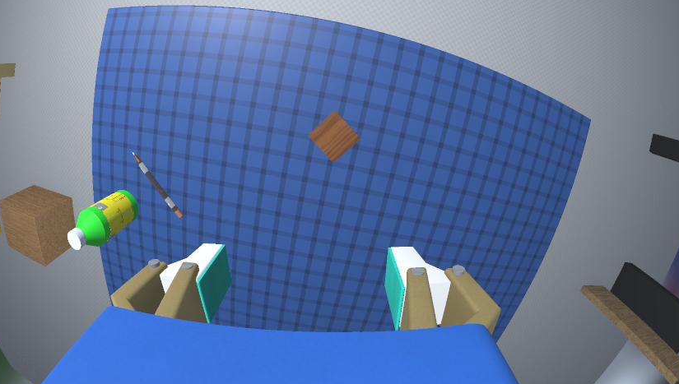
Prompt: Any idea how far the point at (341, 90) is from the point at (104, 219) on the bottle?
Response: about 40.5 centimeters

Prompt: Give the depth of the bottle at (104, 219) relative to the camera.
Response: about 34.8 centimeters

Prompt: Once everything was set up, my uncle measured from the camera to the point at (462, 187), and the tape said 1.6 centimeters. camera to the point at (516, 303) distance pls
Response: about 54.3 centimeters

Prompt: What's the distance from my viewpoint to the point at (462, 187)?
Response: It looks closer to 45.3 centimeters, so I'd double-check that 1.6 centimeters.

